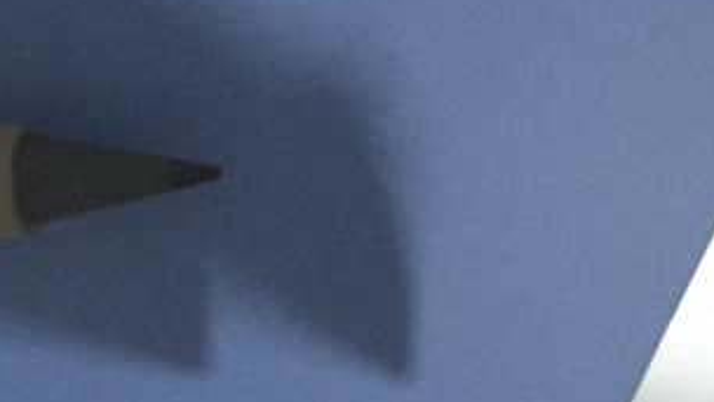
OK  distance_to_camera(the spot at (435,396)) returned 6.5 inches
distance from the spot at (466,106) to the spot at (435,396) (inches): 1.8
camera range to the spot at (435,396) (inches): 6.5
